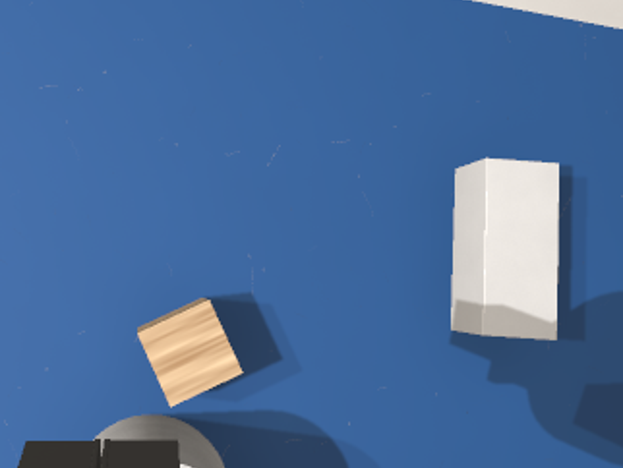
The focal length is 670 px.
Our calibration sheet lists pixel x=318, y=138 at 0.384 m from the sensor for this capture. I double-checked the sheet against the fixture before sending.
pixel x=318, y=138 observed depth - 0.384 m
